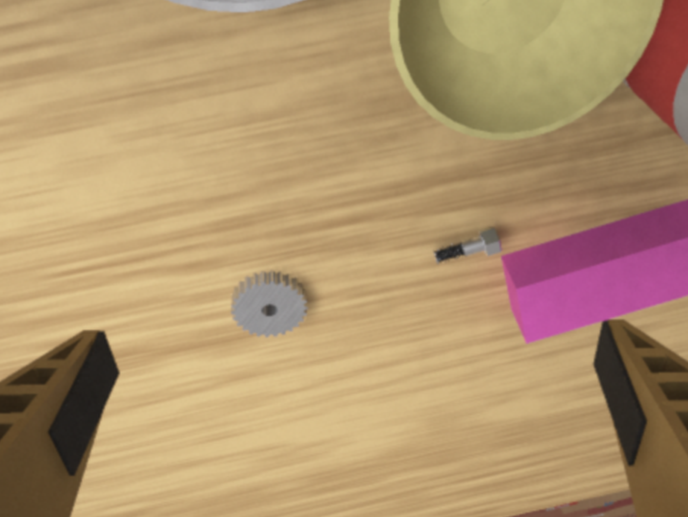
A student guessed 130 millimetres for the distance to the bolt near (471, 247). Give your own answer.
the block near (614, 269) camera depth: 320 millimetres.
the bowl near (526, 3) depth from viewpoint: 256 millimetres.
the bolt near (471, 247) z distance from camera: 324 millimetres.
